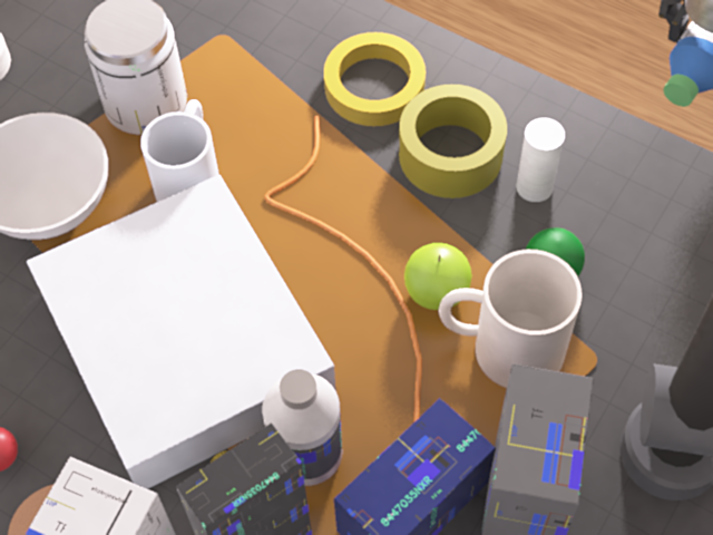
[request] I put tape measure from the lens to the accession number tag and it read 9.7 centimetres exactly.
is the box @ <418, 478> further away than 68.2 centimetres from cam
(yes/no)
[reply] Yes
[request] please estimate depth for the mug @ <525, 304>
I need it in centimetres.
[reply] 116.1 centimetres
